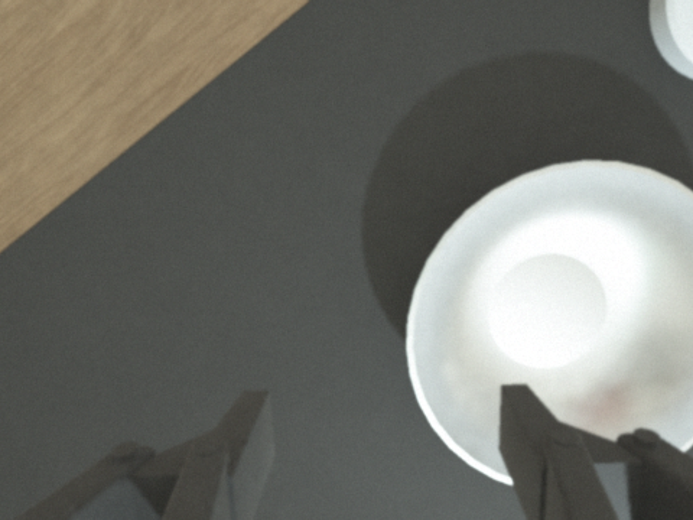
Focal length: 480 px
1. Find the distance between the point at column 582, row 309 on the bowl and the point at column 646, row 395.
6.7 cm
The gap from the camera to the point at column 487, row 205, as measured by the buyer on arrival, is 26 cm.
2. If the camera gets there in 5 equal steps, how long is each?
5.2 cm
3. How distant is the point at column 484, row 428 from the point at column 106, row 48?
110 cm
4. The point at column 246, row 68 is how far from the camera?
29.4 cm
